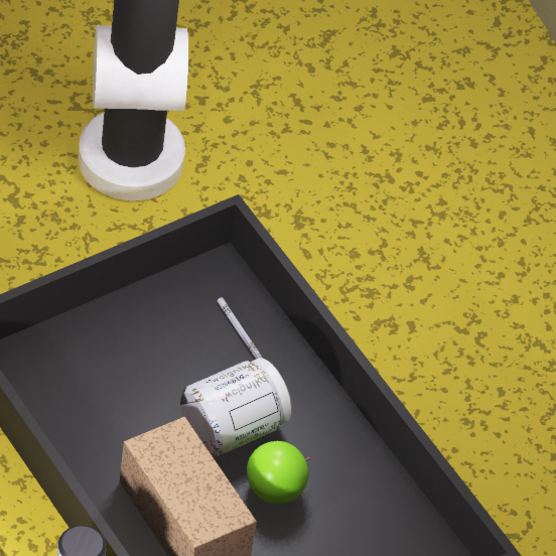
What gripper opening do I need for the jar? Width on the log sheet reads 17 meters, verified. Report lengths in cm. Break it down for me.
17 meters can't be right, so I'll go by the picture.
Distance from the camera ~ 372.0 cm
Edge pixels: (191, 426), (284, 384)
Size in pixels = sqrt((284 - 191)**2 + (426 - 384)**2) = 102 px
Focal length ~ 3200 px
Real size = distance from the camera * size in pixels / focal length = 372.0 * 102 / 3200 = 11.9 cm
